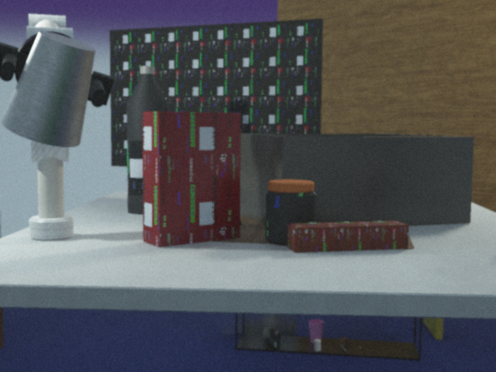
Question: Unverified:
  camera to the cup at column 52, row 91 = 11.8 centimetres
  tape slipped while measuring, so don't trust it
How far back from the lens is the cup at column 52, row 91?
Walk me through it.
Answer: Physical size ≈ 10.8 cm
Edge pixels: (37, 142), (71, 39)
Size in pixels = √((71 - 37)² + (142 - 39)²) = 108 px
Focal length ≈ 650 px
Distance = focal length · physical size / size in pixels = 650 · 10.8 / 108 = 65.0 cm
